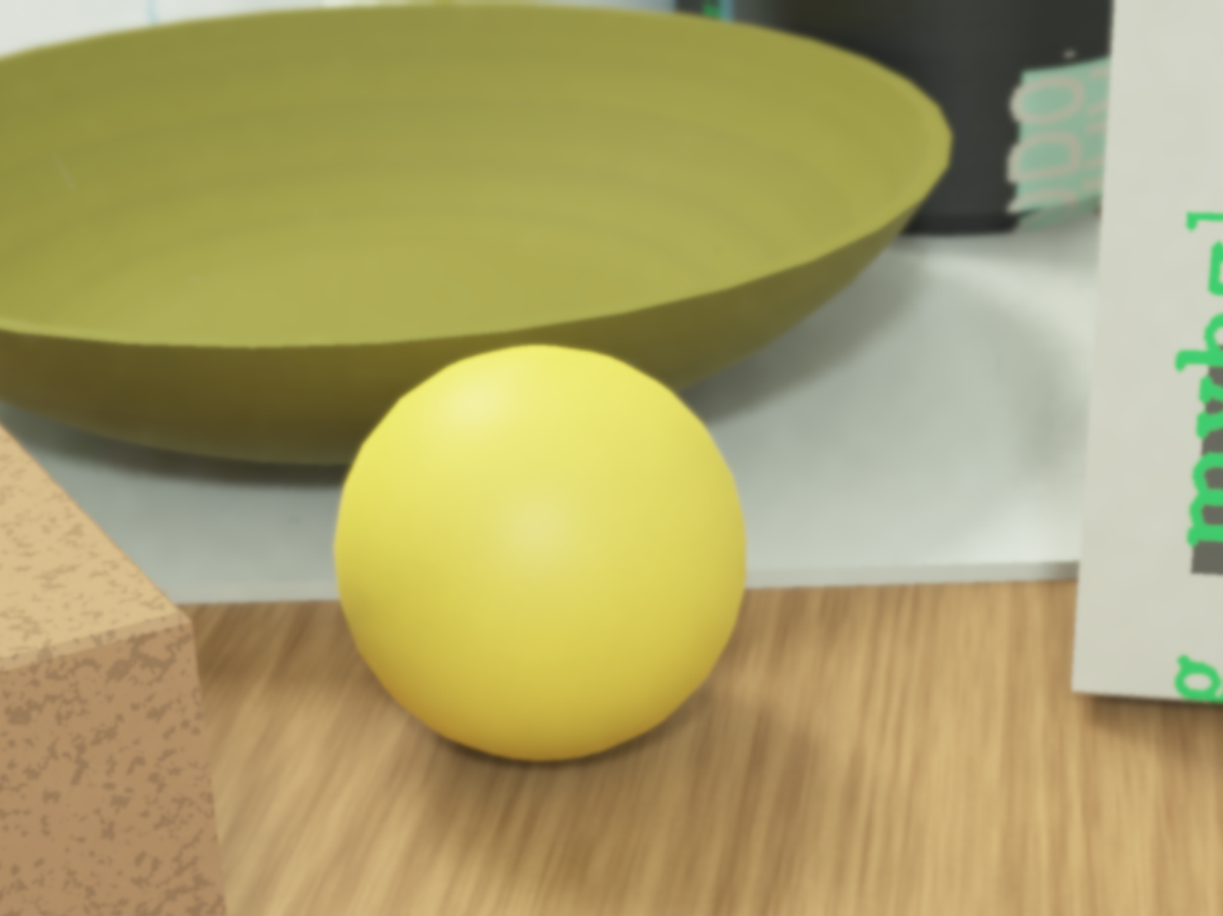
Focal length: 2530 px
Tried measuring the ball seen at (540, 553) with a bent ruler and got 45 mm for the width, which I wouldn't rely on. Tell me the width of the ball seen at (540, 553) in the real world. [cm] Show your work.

Depth ≈ 26.4 cm
Endpoints: (335, 553), (744, 553)
Size in the image = 744 - 335 = 409 px
Physical size = depth * size in the image / focal length = 26.4 * 409 / 2530 = 4.3 cm
